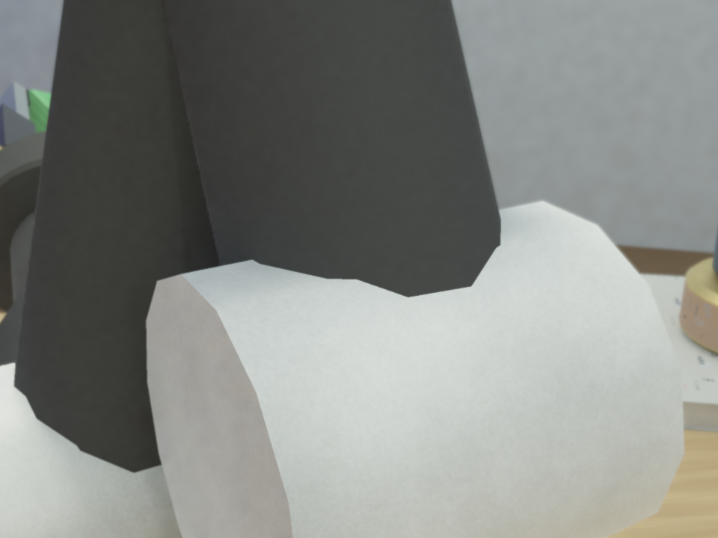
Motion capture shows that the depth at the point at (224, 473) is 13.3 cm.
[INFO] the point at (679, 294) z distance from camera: 43.7 cm
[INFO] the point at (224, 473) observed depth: 13.3 cm
